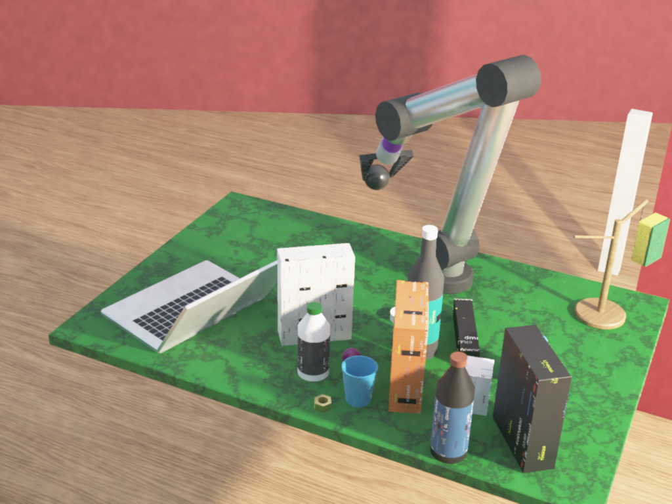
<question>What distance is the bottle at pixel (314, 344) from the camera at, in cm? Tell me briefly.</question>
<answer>It's roughly 193cm from the lens.</answer>
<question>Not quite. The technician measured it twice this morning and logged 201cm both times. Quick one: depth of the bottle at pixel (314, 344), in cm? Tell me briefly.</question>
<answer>It's 201cm.</answer>
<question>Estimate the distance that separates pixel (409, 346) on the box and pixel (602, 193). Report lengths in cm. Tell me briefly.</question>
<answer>308cm</answer>
